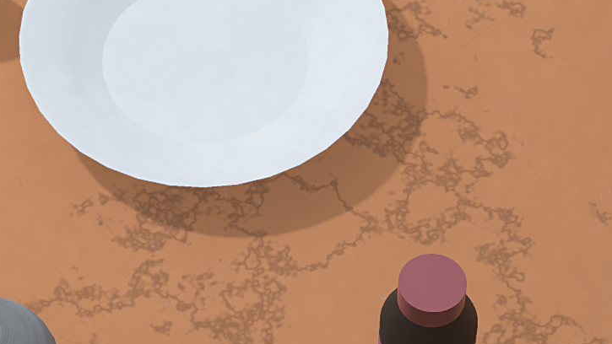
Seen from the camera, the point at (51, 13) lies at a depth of 1.22 m.
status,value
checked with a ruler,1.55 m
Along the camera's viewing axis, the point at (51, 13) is 1.55 m out.
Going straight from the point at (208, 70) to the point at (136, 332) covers 0.2 m.
